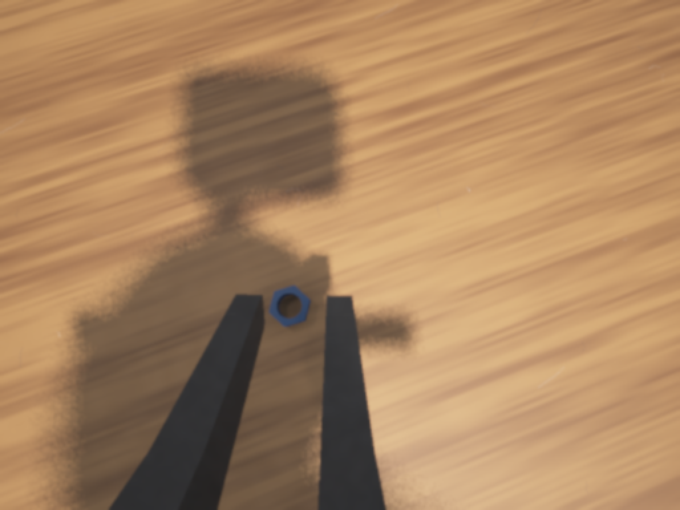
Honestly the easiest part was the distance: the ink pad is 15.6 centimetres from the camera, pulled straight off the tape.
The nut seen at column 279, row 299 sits 13.7 centimetres from the camera.
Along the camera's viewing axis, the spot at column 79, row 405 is 13.4 centimetres out.
